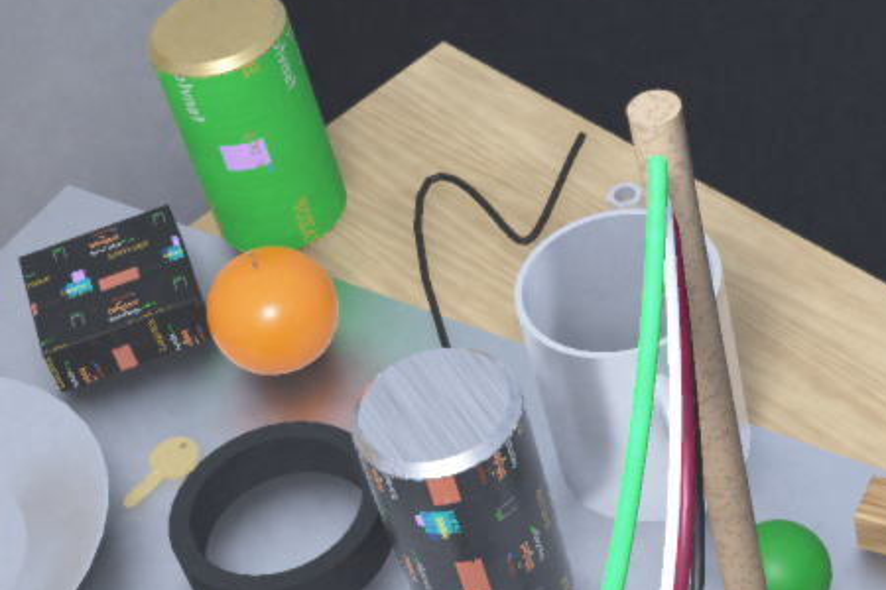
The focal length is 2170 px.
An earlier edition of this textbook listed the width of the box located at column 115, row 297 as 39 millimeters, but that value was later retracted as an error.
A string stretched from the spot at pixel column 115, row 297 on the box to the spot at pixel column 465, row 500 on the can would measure 298 millimeters.
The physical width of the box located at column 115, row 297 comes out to 77 millimeters.
